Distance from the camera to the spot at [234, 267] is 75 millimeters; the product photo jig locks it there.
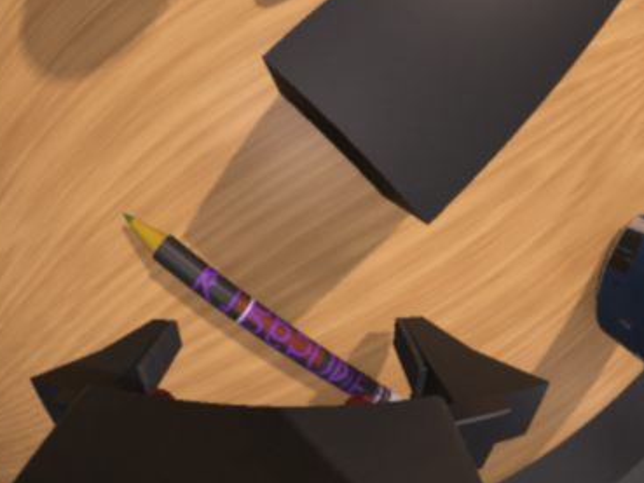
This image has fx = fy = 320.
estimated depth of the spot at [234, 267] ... 75 millimeters
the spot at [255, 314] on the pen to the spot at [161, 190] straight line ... 37 millimeters
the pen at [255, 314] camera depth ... 72 millimeters
